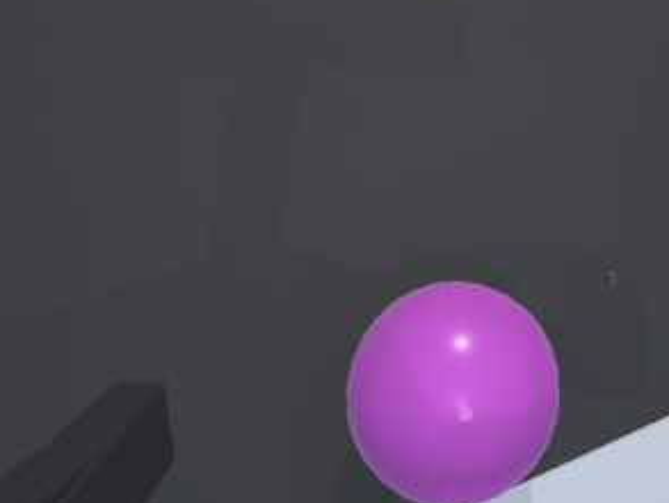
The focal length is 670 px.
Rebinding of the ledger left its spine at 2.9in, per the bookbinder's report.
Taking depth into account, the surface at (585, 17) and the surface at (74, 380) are 8in apart.
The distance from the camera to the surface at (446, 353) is 6in.
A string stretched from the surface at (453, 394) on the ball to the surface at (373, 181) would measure 3in.
